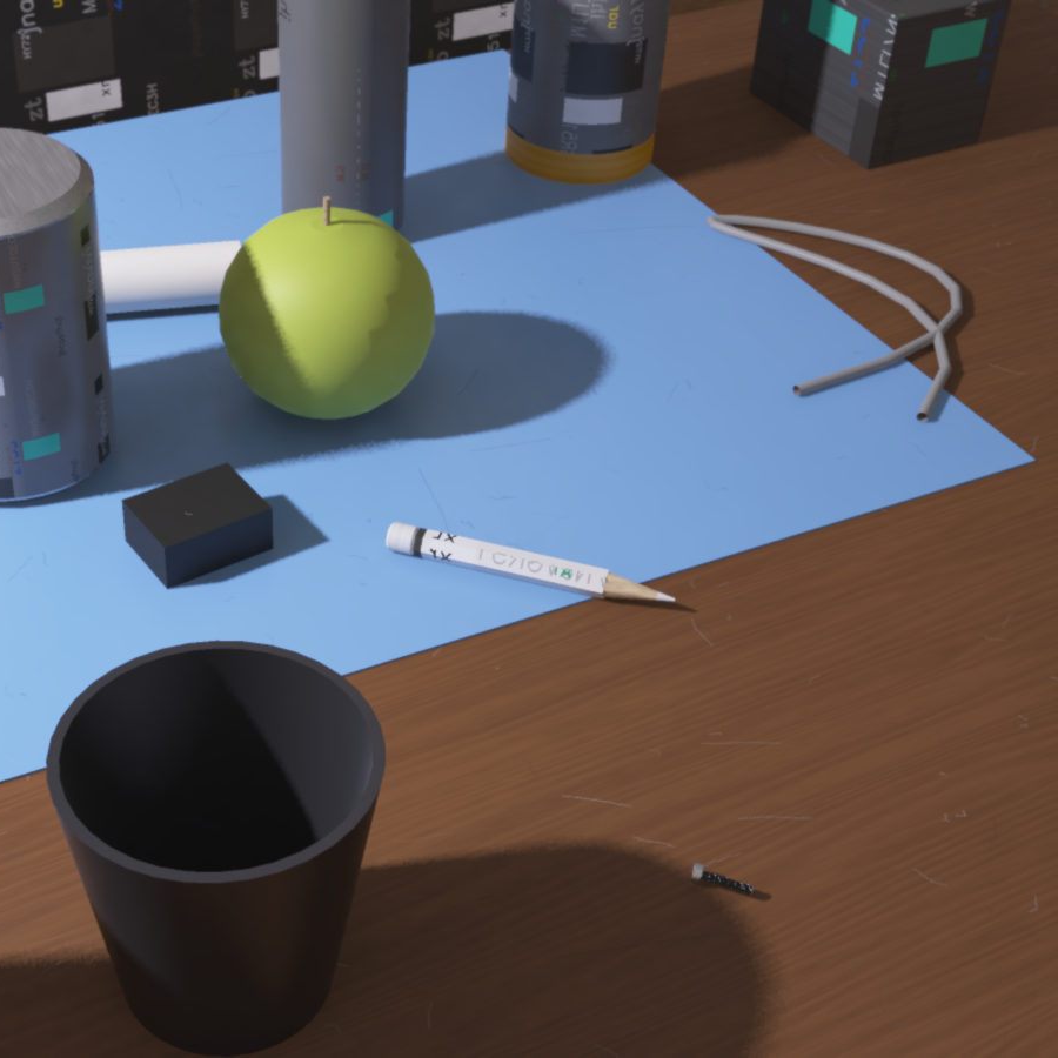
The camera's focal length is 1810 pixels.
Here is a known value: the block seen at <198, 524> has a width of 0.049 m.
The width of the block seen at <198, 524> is 0.049 m.
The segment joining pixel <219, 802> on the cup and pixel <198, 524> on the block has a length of 0.145 m.
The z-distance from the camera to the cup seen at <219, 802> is 0.503 m.
